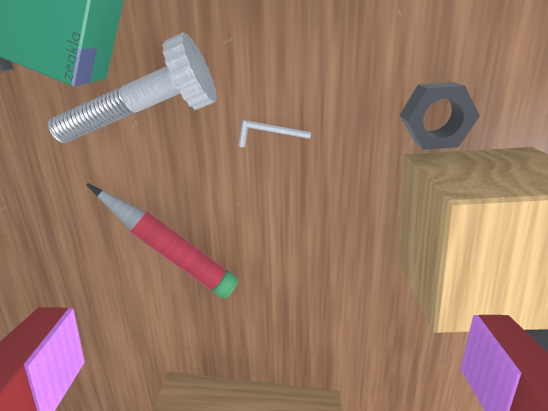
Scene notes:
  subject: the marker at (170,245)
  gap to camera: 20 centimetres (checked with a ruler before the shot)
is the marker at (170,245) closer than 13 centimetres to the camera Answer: No.
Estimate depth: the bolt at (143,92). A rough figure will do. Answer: 16 centimetres.
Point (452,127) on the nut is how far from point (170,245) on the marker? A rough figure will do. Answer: 14 centimetres.
